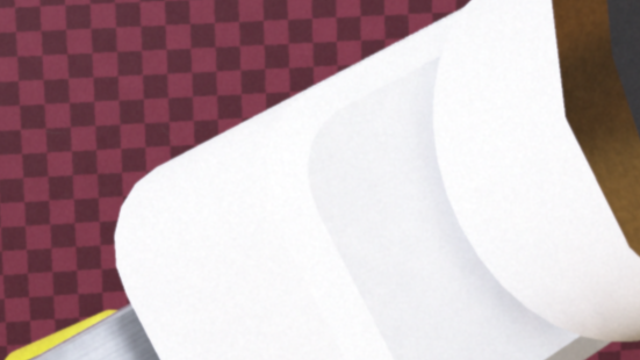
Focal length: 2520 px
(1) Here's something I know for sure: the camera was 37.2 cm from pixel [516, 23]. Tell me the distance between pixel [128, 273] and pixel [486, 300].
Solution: 6.2 cm
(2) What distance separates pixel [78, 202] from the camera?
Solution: 464.1 cm
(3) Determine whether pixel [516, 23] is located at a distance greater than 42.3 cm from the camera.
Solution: no
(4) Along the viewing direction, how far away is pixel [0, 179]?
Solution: 461.1 cm
